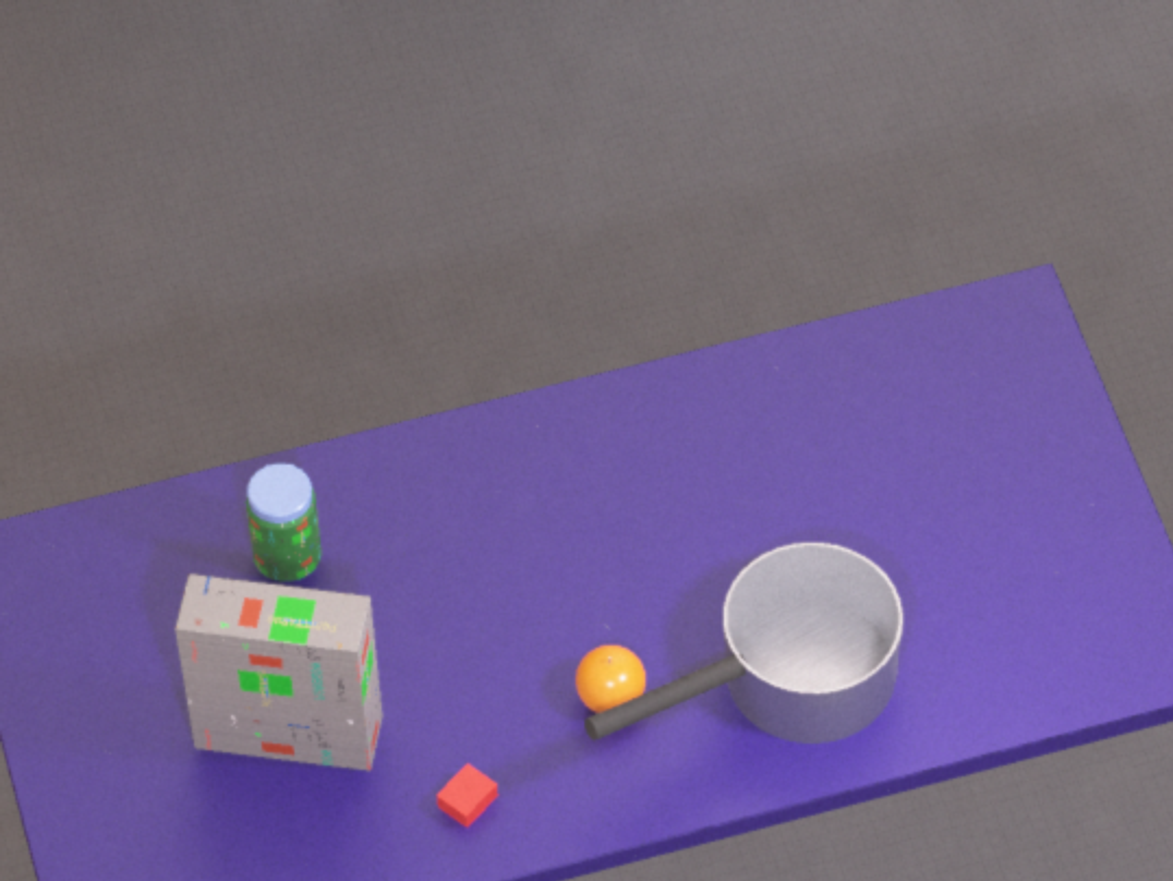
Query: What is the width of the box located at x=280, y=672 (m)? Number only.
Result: 0.18
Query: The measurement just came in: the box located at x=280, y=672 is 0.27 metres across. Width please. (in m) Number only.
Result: 0.27
